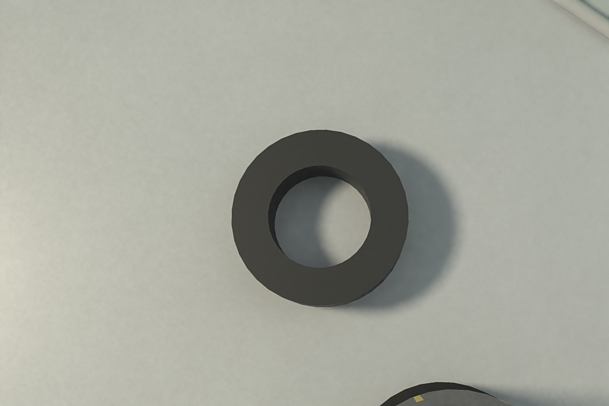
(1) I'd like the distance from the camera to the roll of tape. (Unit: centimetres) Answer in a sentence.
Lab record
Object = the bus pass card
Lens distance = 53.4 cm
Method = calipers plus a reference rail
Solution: The camera sees the roll of tape at a depth of 27 cm.
